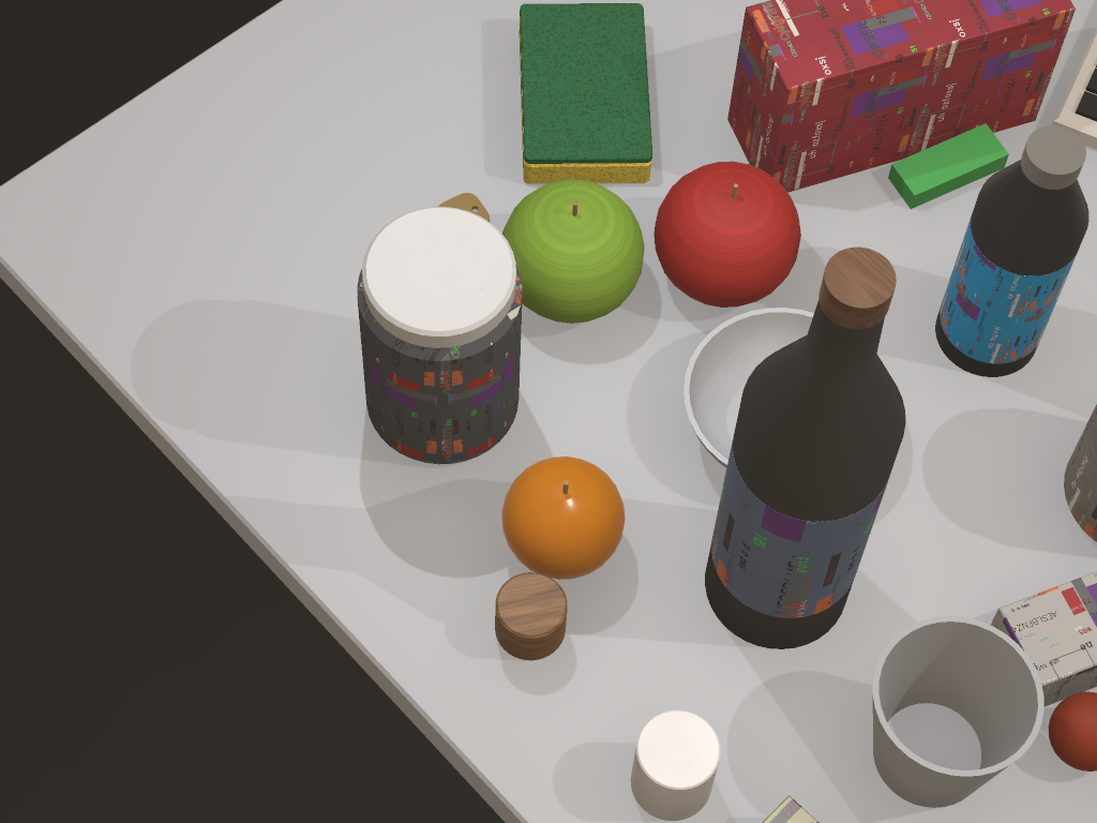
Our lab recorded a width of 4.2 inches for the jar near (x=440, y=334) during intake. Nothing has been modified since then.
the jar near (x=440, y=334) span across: 4.2 inches.
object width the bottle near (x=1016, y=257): 3 inches.
